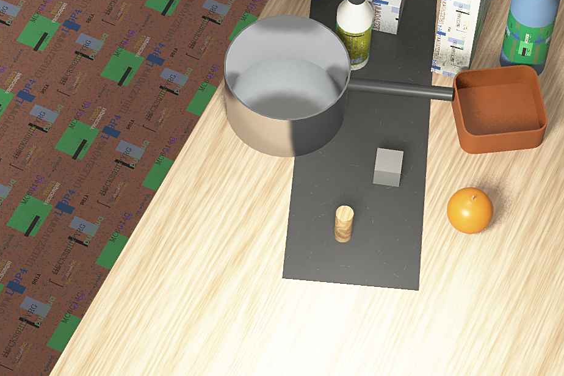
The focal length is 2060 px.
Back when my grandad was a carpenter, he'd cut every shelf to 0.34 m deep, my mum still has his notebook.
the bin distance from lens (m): 3.35
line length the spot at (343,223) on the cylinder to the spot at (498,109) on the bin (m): 0.36
